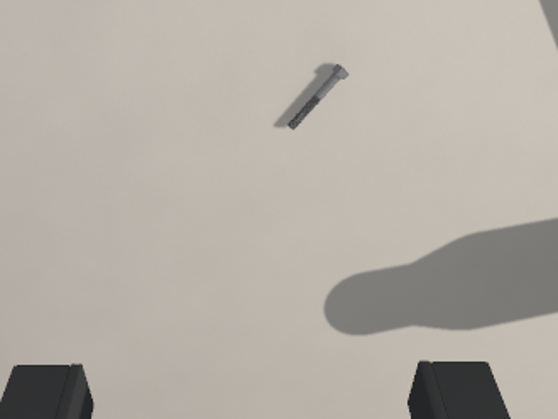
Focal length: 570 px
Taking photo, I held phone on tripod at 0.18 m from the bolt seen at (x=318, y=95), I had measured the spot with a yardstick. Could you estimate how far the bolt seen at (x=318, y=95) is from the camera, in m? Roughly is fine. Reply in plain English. You said it's 0.18 m.
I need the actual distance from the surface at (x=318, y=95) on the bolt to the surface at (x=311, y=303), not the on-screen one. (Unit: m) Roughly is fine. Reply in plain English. Straight line: 0.09 m.
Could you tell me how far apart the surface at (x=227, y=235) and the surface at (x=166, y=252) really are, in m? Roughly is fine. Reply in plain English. I get 0.02 m.
